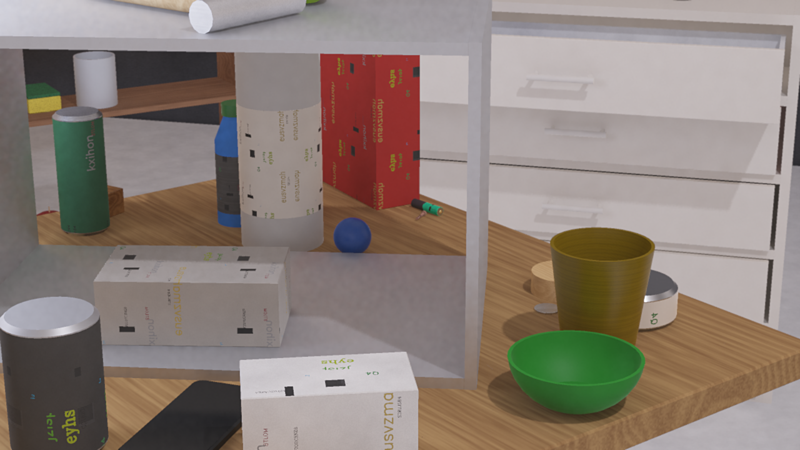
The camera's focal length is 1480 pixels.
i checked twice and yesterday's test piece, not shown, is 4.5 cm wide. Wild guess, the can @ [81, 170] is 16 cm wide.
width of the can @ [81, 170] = 5 cm
